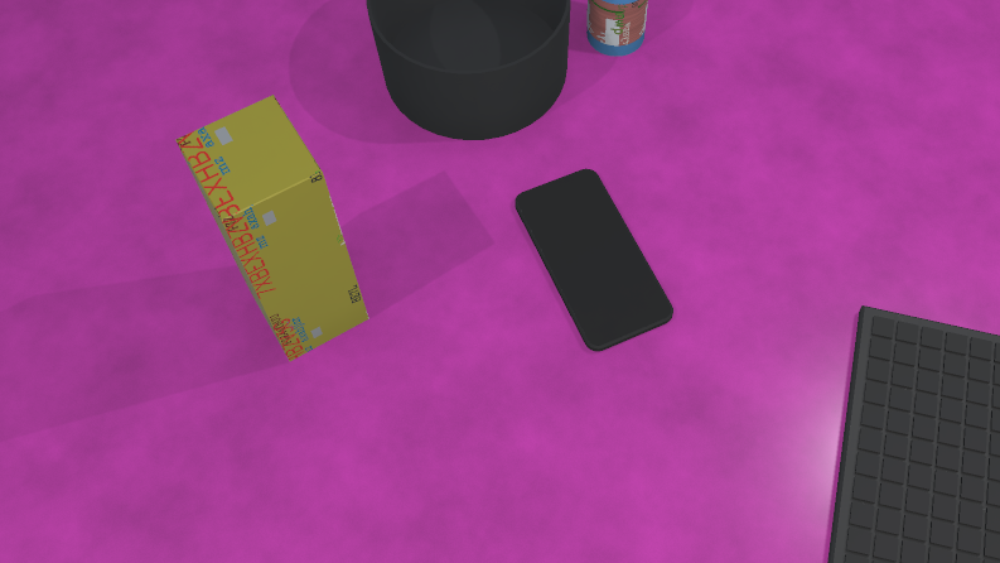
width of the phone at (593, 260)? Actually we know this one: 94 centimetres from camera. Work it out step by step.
Depth = 94.0 cm (given)
Edges: (553, 279), (633, 237)
Span in pixels = sqrt((633 - 553)^2 + (279 - 237)^2) = 90 px
Focal length: about 1140 px
Actual span = depth * span in pixels / focal length = 94.0 * 90 / 1140 = 7.4 cm
